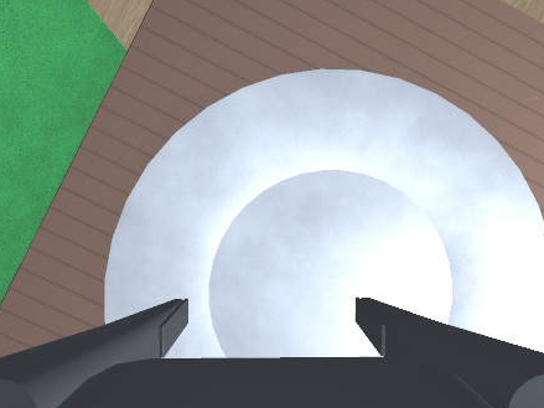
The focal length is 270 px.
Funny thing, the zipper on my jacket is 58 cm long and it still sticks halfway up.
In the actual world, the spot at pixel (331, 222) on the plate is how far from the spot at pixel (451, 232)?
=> Around 7.5 cm.
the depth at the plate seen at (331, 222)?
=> Around 16.5 cm.
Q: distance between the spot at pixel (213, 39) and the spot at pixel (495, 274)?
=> Around 22.4 cm.
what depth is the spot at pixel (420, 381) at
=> Around 3.6 cm.
